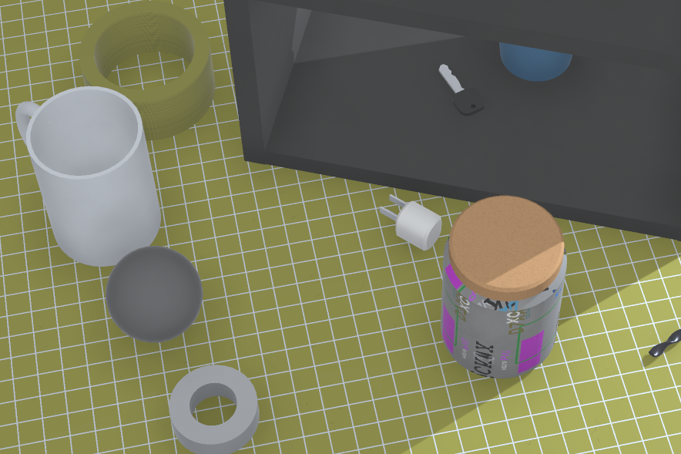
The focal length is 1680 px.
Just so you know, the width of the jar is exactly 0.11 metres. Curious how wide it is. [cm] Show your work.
Physical size ≈ 11.0 cm (from the question)
There's nothing to calculate: the width is 11.0 cm.
